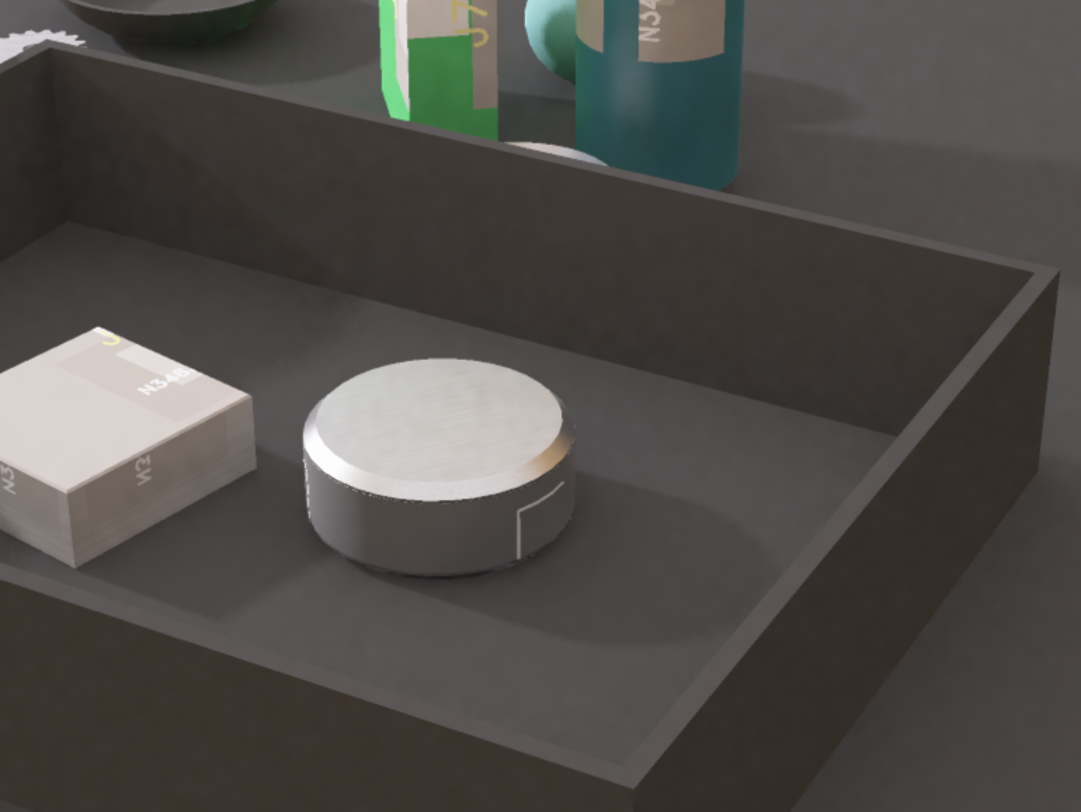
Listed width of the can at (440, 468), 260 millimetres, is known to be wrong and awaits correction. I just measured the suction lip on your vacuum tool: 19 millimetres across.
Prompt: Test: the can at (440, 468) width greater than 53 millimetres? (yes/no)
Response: Yes.

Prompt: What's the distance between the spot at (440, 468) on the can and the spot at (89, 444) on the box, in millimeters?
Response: 113 millimetres.

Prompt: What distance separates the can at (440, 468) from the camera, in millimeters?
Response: 790 millimetres.

